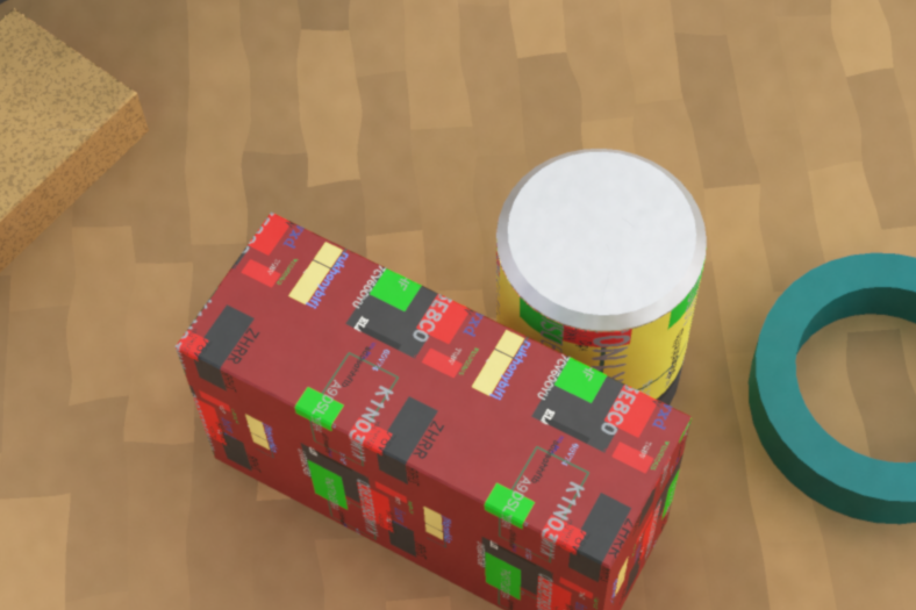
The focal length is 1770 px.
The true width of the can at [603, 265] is 7.2 cm.
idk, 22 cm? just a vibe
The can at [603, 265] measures 7.2 cm across.
